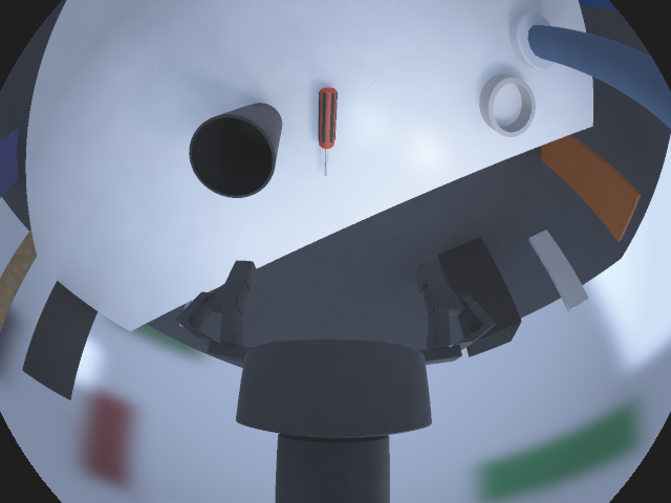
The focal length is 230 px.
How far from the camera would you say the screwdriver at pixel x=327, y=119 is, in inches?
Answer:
Approx. 9.7 in
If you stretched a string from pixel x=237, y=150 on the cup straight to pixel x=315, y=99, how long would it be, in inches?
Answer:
Approx. 4.6 in
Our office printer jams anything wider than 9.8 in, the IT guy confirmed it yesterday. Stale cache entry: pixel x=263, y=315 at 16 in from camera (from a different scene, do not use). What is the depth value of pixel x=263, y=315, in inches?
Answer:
Approx. 100.1 in
